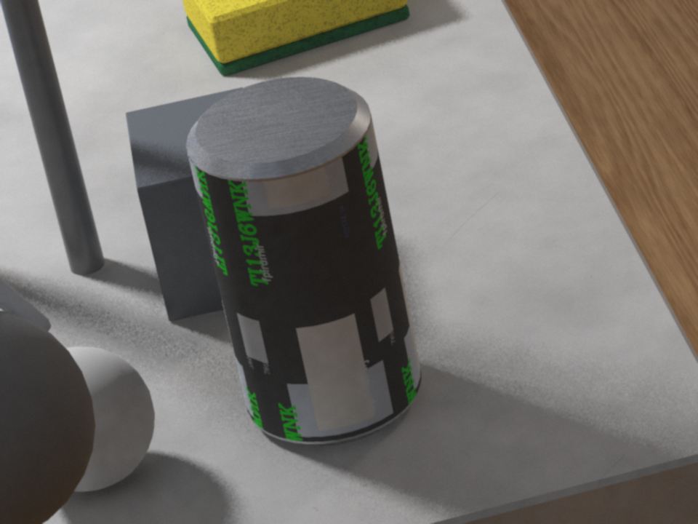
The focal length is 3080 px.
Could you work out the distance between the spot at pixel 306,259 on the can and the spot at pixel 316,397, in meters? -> Straight line: 0.059 metres.
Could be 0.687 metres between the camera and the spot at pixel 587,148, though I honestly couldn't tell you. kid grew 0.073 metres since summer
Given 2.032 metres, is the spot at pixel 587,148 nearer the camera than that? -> no
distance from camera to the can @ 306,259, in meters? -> I'd estimate 1.076 metres.
